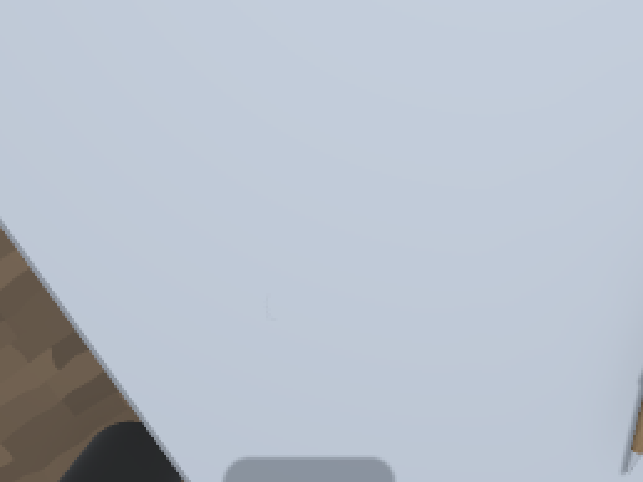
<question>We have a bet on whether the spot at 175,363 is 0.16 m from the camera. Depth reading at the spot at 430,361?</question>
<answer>about 0.206 m</answer>
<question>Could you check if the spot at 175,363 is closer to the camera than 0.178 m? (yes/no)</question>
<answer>no</answer>
